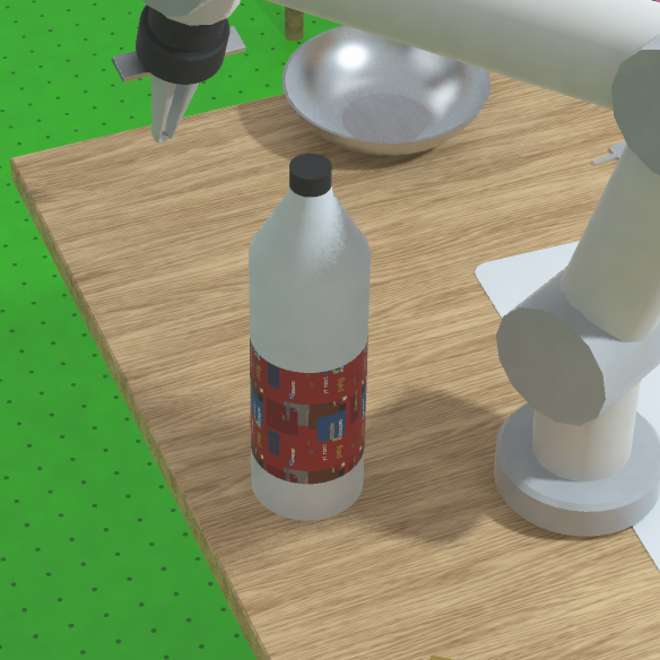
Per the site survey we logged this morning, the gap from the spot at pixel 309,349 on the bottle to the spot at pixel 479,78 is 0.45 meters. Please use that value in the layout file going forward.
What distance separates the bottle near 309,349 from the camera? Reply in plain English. Relative to the camera, the bottle near 309,349 sits at a depth of 1.36 meters.
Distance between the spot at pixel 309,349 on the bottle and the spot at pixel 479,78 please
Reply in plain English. Measured in 3D, the distance from the spot at pixel 309,349 on the bottle to the spot at pixel 479,78 is 0.45 meters.
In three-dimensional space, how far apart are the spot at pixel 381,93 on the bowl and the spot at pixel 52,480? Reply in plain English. Measured in 3D, the distance from the spot at pixel 381,93 on the bowl to the spot at pixel 52,480 is 0.66 meters.
